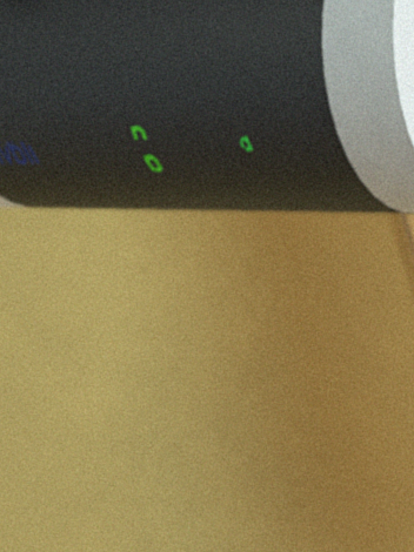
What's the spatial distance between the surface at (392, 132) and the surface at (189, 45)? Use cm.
Looks like 4.7 centimeters.
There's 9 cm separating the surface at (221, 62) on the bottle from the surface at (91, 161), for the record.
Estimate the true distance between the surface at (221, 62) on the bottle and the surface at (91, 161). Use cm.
According to the information above, 9 centimeters.
